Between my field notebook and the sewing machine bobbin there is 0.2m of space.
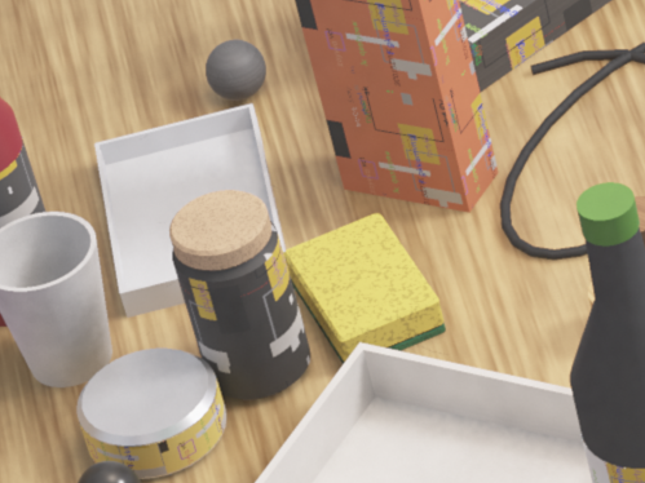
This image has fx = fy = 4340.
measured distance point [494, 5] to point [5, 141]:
0.4m.
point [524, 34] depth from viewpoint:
2.8m.
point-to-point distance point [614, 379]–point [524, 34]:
0.6m.
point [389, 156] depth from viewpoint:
2.7m.
